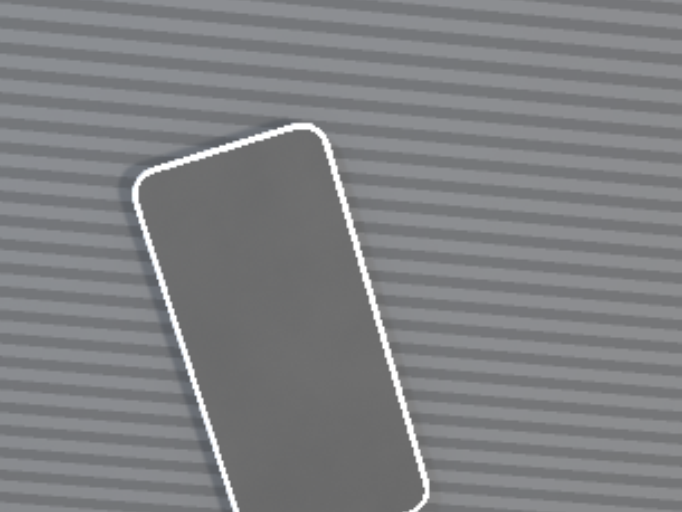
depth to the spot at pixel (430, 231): 0.334 m
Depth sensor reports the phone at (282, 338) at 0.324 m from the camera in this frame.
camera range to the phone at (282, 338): 0.324 m
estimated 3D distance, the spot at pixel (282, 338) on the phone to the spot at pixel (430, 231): 0.069 m
